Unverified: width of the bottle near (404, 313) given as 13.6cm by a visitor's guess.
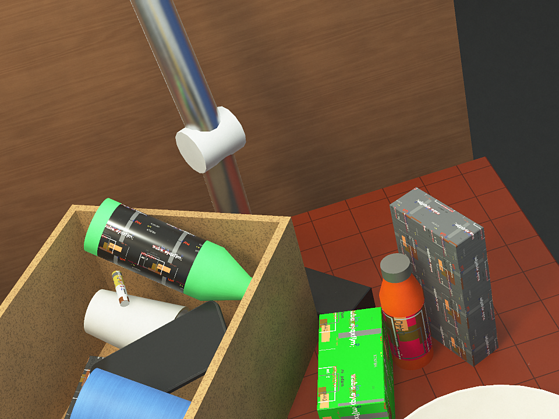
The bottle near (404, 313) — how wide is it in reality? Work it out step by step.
Depth ≈ 111.0 cm
Edges: (383, 315), (425, 307)
Size in the image = √((425 - 383)² + (315 - 307)²) = 43 px
Focal length ≈ 1090 px
Actual size = depth · size in the image / focal length = 111.0 · 43 / 1090 = 4.4 cm
